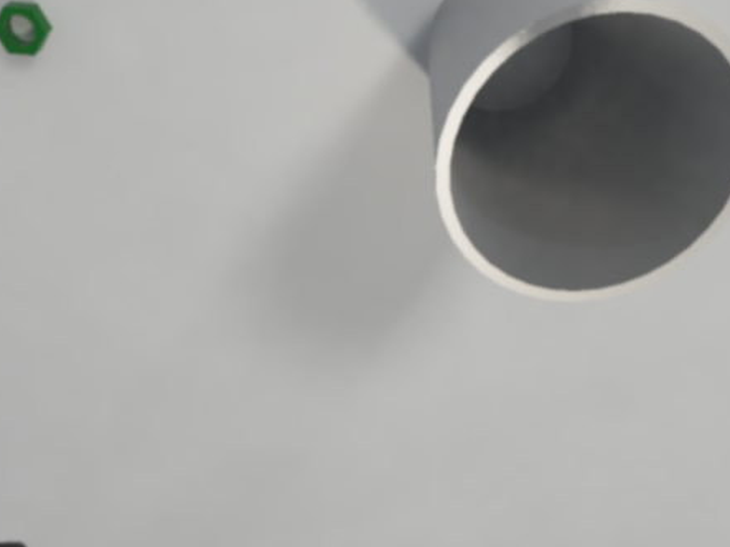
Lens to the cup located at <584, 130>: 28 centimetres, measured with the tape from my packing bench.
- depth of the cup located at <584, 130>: 28 centimetres
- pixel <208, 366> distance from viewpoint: 37 centimetres
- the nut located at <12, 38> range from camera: 29 centimetres
